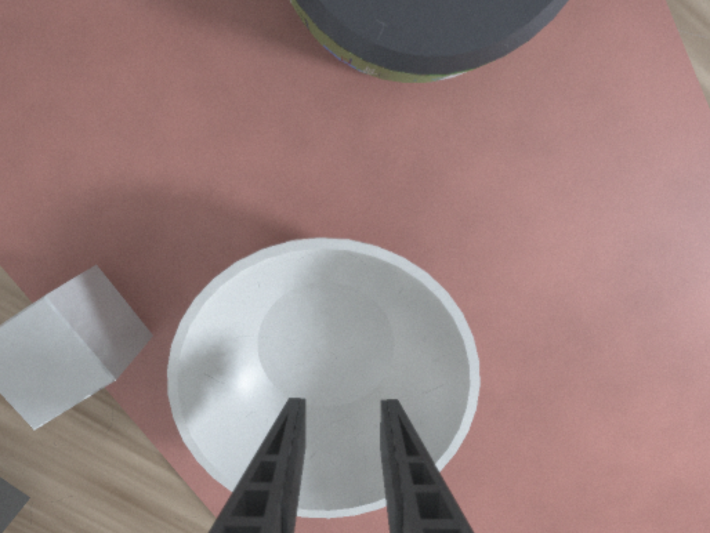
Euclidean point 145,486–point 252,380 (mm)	71
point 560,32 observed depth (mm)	151
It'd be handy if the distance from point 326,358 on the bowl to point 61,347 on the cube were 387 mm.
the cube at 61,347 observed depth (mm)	140
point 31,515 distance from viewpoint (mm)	197
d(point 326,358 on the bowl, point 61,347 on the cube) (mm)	85
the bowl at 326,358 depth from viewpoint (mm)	176
